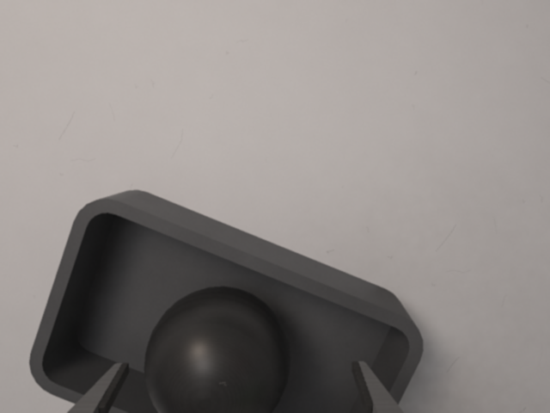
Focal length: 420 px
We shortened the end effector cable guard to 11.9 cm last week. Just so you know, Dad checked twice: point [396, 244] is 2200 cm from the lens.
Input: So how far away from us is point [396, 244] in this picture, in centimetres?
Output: That 2200 cm doesn't fit this picture. I'd estimate 22.1 cm.
